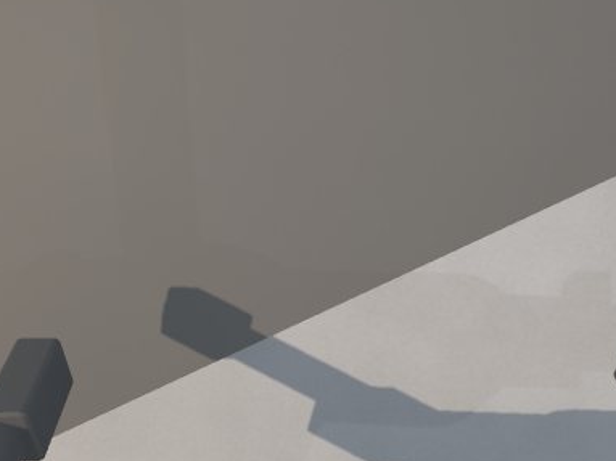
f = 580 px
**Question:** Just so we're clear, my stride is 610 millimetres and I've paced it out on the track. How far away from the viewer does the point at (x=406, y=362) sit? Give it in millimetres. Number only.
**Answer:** 128

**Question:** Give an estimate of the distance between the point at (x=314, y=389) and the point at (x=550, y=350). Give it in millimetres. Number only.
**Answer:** 52

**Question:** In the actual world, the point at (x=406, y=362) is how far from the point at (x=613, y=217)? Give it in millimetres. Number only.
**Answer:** 52

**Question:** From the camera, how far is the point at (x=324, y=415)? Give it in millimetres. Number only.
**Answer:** 134

